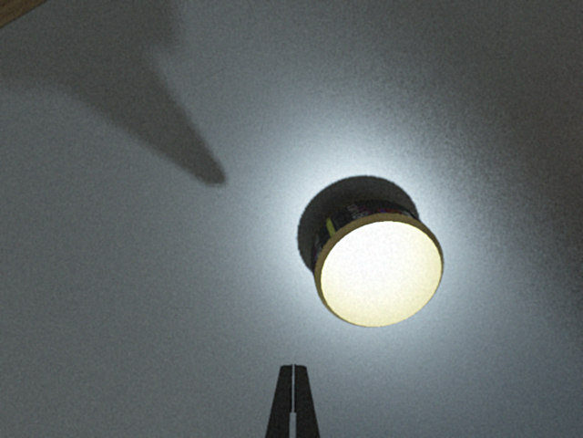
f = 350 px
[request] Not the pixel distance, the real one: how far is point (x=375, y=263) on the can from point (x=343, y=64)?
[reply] From point (x=375, y=263) on the can to point (x=343, y=64) it is 122 millimetres.
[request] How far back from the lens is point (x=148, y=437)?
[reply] The range from the camera to point (x=148, y=437) is 317 millimetres.
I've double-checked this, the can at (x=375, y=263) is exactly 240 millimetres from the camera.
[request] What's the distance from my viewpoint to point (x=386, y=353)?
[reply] The distance from the camera to point (x=386, y=353) is 321 millimetres.
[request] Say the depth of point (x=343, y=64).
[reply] The camera sees point (x=343, y=64) at a depth of 227 millimetres.
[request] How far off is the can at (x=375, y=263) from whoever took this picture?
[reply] Along the camera's viewing axis, the can at (x=375, y=263) is 240 millimetres out.
